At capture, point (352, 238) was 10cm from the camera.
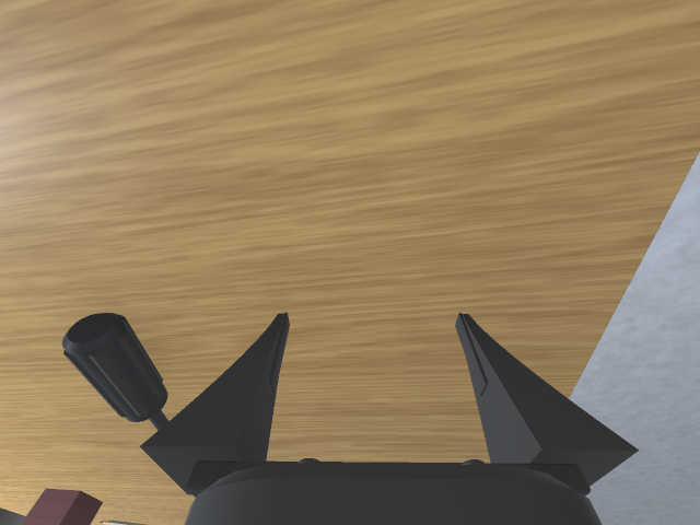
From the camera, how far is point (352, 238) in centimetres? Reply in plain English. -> The depth is 10 cm.
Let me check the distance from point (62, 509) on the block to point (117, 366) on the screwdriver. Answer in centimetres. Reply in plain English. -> Straight line: 34.7 cm.
